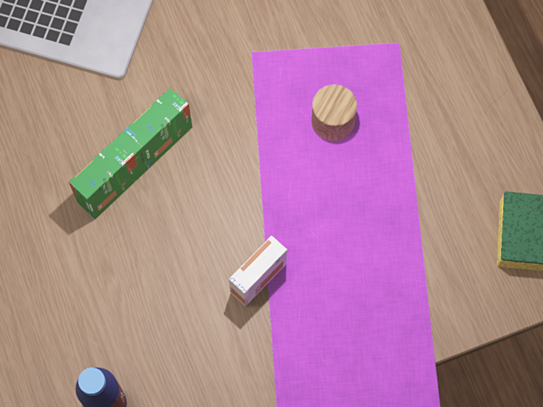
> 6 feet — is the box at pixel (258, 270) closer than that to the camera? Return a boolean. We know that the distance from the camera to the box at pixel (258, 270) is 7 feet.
false
